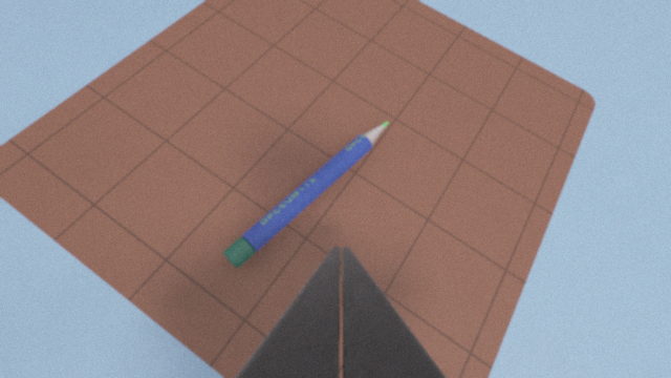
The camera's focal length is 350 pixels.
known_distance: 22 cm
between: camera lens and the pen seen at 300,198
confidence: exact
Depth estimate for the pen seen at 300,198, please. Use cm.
22
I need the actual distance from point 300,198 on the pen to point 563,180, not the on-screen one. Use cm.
20.1
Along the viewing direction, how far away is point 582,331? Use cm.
21.9
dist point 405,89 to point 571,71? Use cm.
16.3
